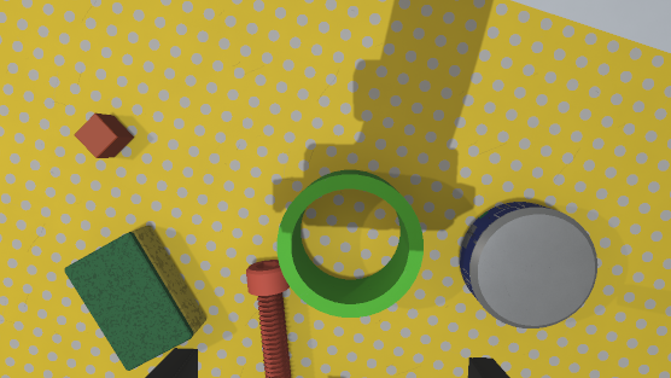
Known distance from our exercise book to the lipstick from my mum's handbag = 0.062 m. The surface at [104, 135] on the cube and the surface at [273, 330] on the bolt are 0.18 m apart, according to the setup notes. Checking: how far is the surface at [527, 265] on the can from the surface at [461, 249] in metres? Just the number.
0.045
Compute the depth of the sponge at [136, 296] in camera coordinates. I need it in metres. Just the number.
0.275
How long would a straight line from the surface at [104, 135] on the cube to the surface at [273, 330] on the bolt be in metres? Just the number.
0.18
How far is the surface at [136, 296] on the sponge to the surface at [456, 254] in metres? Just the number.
0.232
